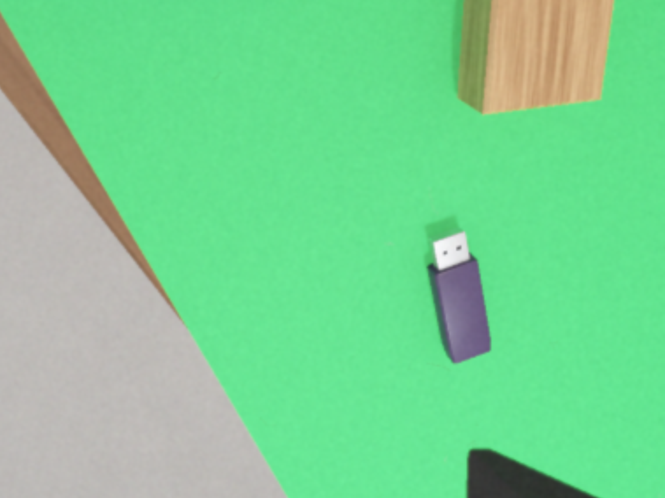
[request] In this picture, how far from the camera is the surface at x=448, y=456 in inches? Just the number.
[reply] 15.8
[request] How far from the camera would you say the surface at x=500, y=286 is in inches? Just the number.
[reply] 14.6
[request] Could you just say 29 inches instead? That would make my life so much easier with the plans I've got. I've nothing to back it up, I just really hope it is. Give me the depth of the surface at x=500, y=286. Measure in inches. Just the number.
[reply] 14.6
